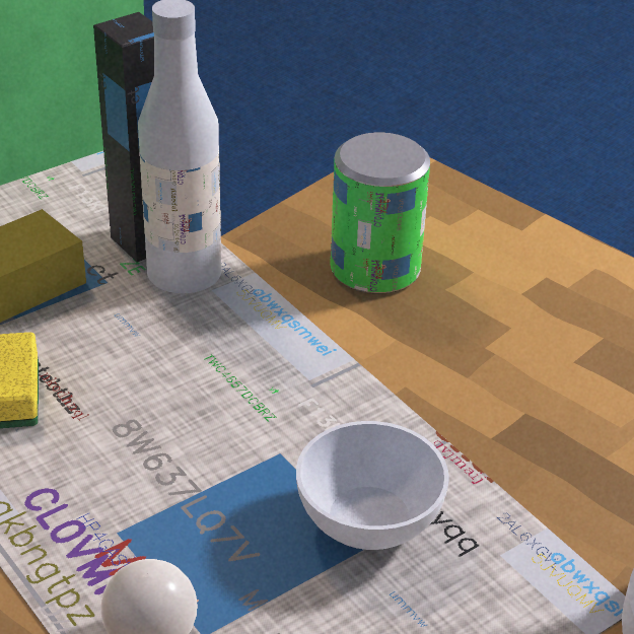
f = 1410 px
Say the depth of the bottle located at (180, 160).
Around 104.3 centimetres.

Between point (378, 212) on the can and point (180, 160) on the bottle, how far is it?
Somewhere around 15.6 centimetres.

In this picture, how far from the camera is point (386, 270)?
About 110.8 centimetres from the camera.

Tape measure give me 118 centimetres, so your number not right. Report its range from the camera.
It's 118 centimetres, as stated.

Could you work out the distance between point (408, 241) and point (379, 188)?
It comes to 6.4 centimetres.

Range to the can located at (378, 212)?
It's 114.3 centimetres away.

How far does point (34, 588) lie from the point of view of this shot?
The depth is 93.6 centimetres.

